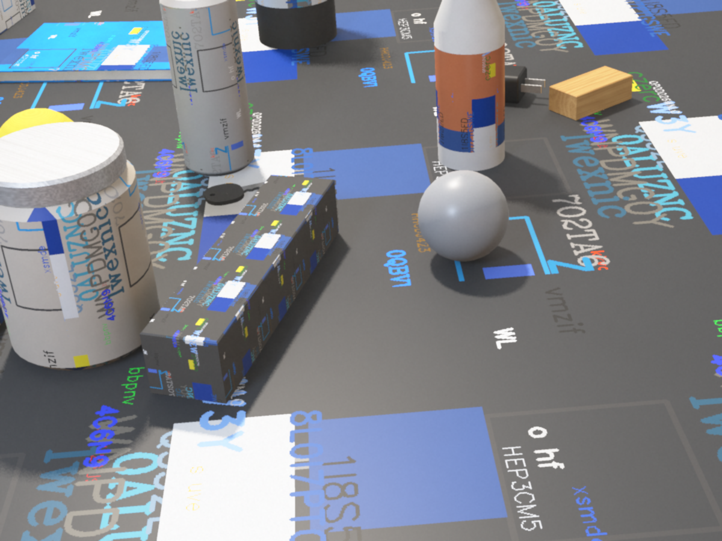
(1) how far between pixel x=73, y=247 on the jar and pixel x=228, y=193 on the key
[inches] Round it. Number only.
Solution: 9
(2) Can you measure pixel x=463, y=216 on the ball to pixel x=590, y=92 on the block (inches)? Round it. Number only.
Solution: 10
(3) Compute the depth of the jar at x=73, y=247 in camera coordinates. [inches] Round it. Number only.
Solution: 24
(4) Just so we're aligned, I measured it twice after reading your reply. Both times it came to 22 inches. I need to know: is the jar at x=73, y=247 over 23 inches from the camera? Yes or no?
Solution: no
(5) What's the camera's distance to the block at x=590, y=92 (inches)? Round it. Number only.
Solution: 33
